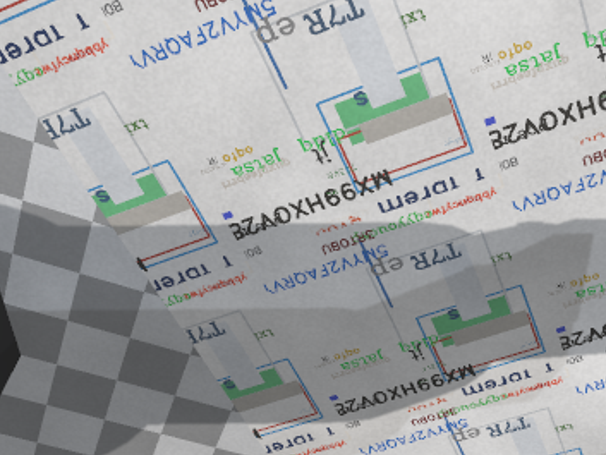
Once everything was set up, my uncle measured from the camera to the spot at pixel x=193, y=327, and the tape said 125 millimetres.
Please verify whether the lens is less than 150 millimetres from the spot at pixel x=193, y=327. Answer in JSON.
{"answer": true}
